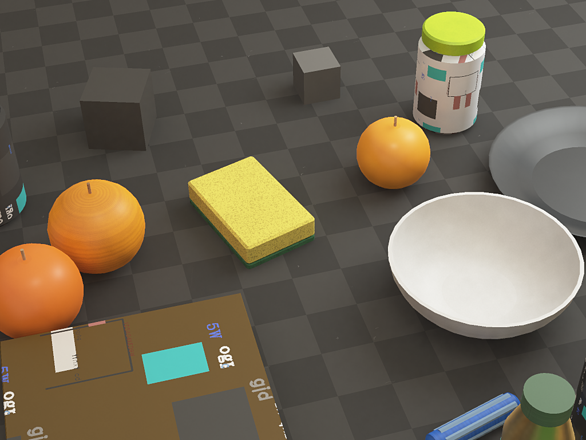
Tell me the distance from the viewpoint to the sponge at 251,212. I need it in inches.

about 34.5 in

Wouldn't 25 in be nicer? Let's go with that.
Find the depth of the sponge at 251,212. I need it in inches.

about 34.5 in

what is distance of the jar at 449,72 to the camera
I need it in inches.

about 37.1 in

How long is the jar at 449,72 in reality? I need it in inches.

about 4.6 in

